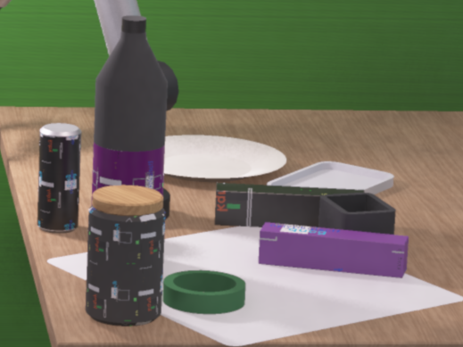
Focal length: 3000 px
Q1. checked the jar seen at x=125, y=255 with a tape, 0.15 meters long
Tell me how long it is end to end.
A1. 0.15 meters

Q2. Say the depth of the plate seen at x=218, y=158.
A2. 3.86 meters

